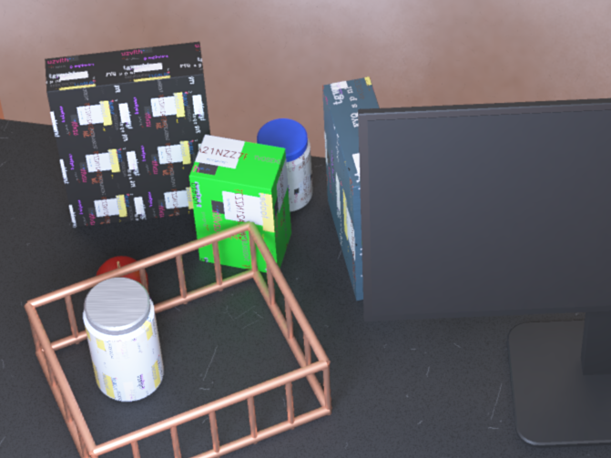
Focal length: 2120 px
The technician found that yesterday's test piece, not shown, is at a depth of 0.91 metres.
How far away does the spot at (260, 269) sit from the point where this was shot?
2.55 metres
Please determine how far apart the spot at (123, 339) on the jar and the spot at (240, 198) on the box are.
0.23 metres
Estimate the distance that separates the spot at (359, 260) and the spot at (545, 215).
0.34 metres
